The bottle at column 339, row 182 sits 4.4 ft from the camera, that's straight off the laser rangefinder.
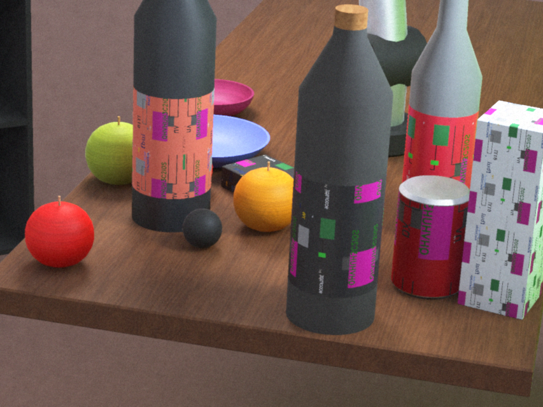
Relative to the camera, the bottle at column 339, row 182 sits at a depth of 4.4 ft.
